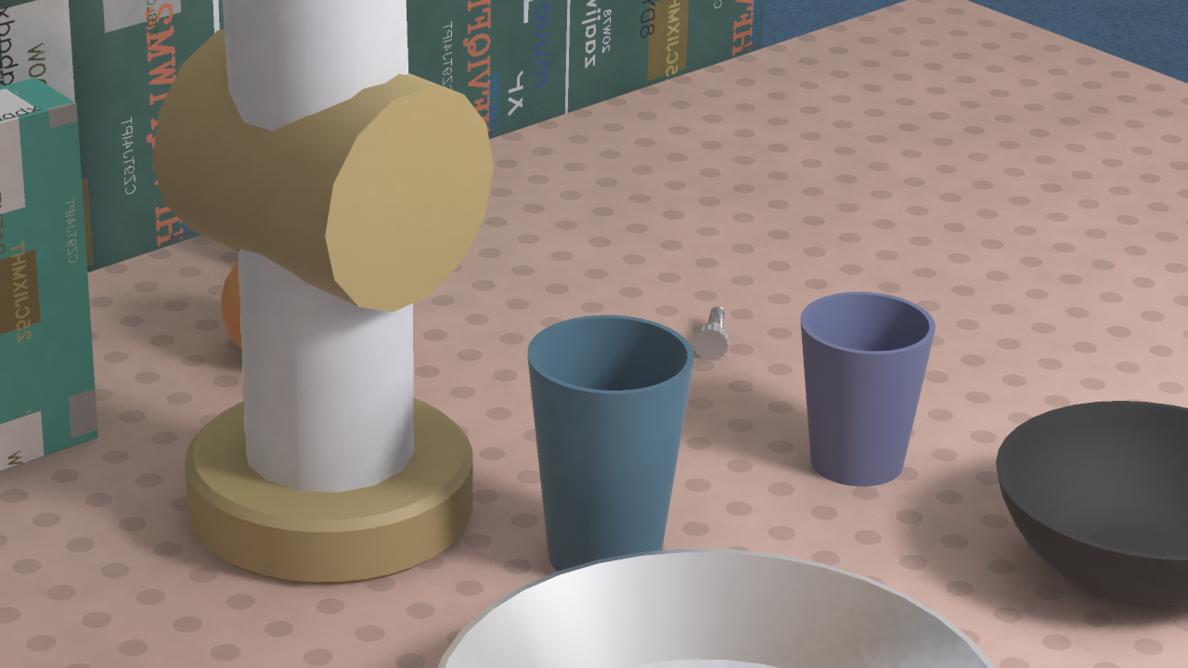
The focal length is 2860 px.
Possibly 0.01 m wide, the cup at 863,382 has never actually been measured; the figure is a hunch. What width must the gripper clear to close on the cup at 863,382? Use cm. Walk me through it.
Distance from the camera ≈ 139.7 cm
Edge pixels: (805, 393), (922, 384)
Size in pixels = √((922 − 805)² + (393 − 384)²) = 117 px
Actual size = distance from the camera × size in pixels ÷ focal length = 139.7 × 117 ÷ 2860 = 5.7 cm
